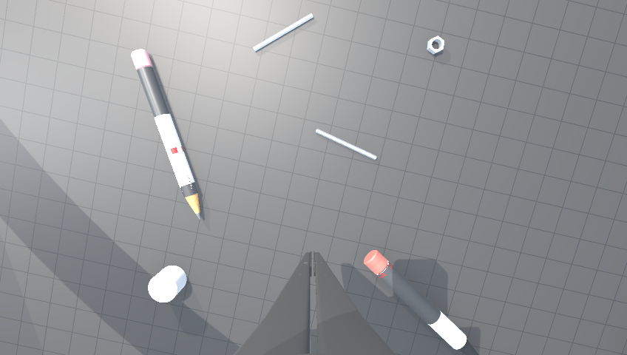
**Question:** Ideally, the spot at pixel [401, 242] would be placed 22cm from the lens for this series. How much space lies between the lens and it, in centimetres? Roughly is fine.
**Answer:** 25cm

